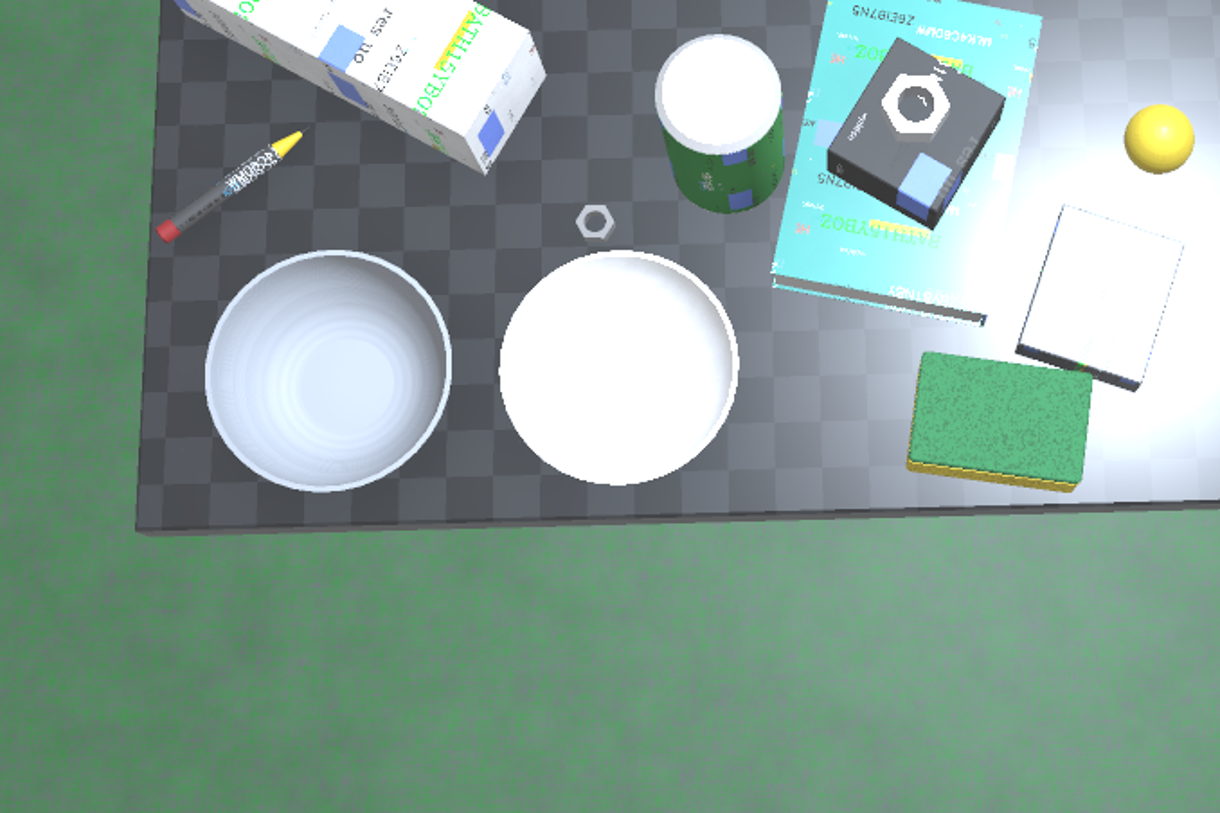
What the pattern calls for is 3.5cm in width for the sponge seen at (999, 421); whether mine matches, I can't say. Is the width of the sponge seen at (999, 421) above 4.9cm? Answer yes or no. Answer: Yes
